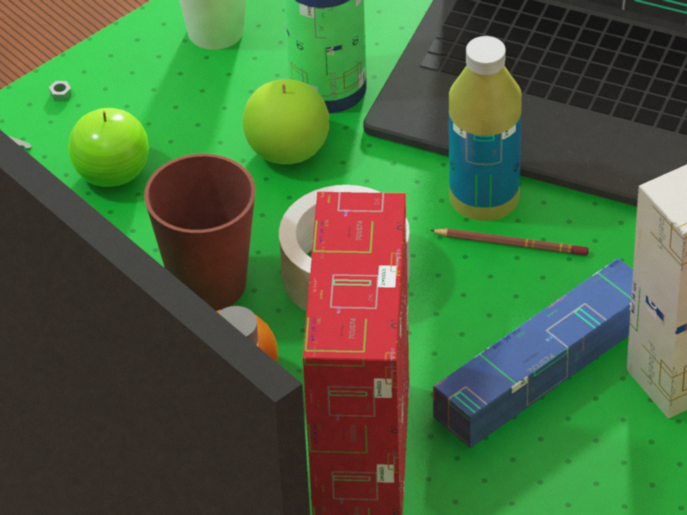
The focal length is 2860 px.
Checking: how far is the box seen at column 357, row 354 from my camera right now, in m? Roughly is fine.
1.9 m.
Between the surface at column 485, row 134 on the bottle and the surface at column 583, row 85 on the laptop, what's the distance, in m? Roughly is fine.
0.2 m.
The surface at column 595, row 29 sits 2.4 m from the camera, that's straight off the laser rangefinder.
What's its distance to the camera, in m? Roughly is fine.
2.4 m.
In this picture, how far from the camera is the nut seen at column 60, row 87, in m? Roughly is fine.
2.4 m.
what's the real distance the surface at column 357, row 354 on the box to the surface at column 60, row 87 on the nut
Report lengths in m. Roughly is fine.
0.6 m.
